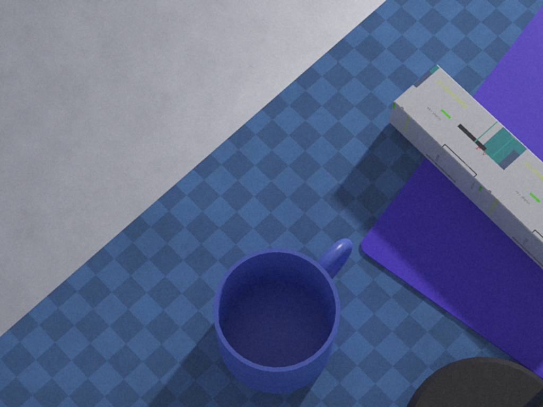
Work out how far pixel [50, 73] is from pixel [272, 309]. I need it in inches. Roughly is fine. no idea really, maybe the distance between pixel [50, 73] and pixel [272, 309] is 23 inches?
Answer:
46
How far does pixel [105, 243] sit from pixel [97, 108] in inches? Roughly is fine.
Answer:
10
